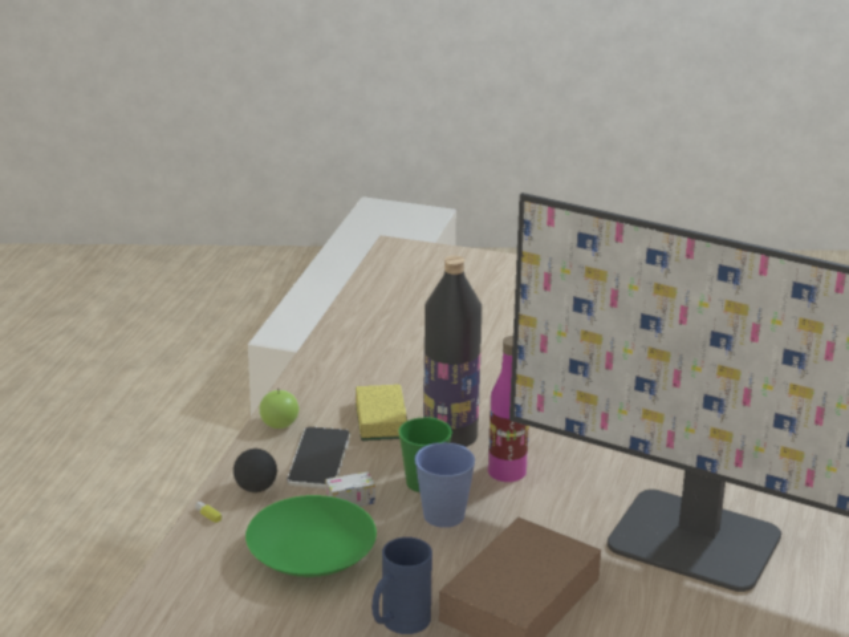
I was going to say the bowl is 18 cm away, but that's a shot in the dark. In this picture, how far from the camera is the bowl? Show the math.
Actual size: about 18.4 cm
Opposite edges: (246, 536), (376, 536)
Size in the image = 376 - 246 = 130 px
Focal length: about 1630 px
Distance = focal length * actual size / size in the image = 1630 * 18.4 / 130 = 230.7 cm
